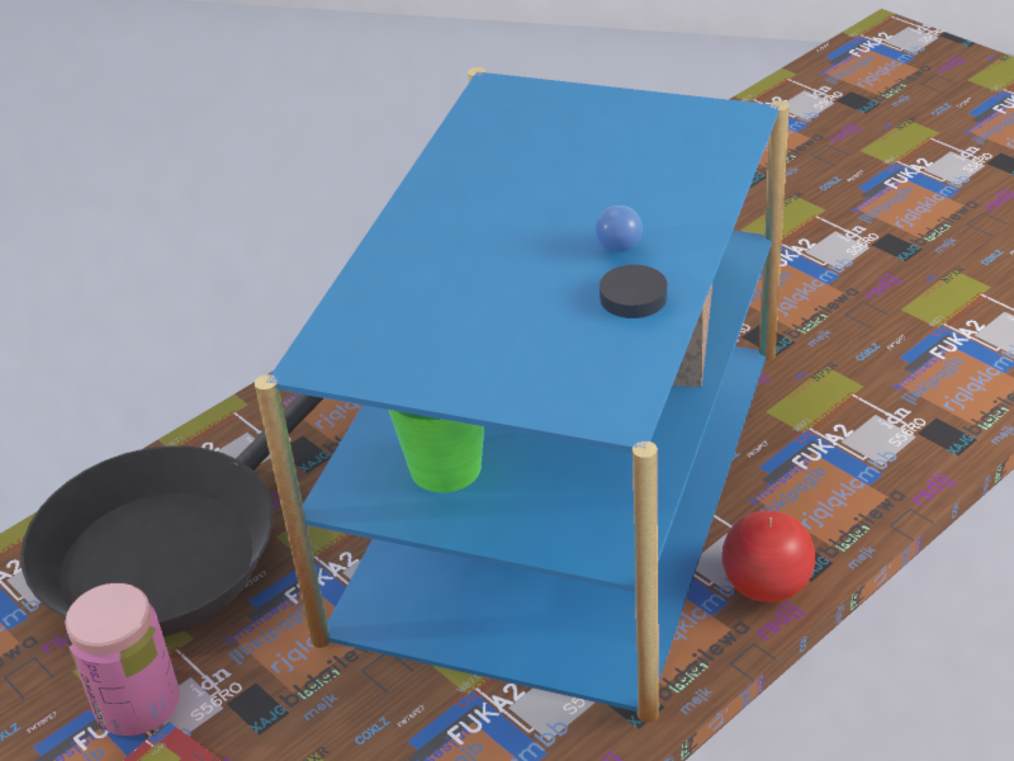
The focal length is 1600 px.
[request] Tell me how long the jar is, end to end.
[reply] around 13 cm
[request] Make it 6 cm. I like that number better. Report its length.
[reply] Probably 13 cm.
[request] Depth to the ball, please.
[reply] The depth is 133 cm.
